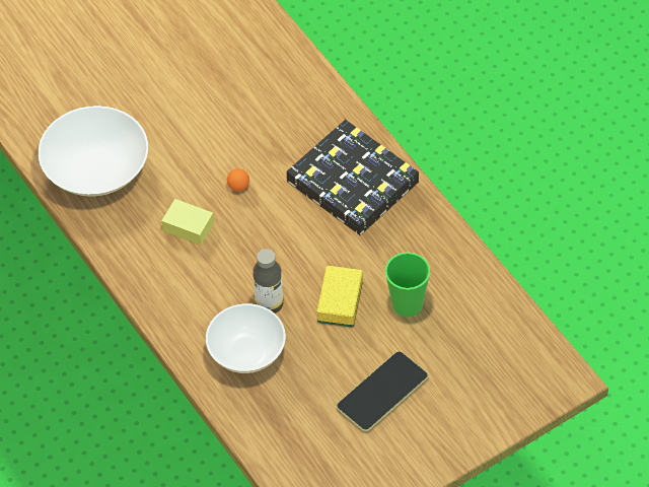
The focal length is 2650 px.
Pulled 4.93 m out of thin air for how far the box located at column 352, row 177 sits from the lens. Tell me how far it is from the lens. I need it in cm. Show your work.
Physical span ≈ 17.9 cm
Opposite edges: (313, 148), (392, 206)
Apparent span = sqrt((392 - 313)^2 + (206 - 148)^2) = 98 px
Depth = focal length * physical span / apparent span = 2650 * 17.9 / 98 = 484.0 cm
